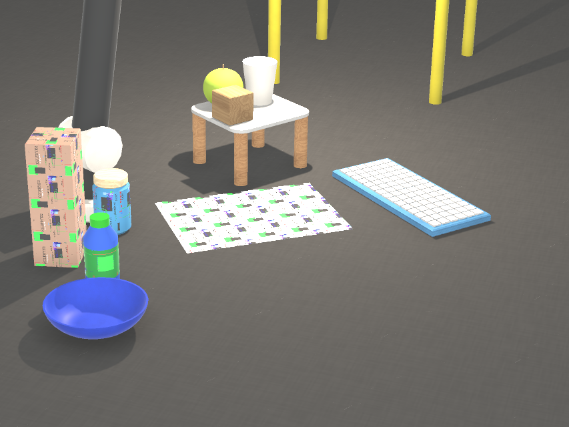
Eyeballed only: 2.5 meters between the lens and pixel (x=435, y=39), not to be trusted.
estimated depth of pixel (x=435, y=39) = 2.6 meters
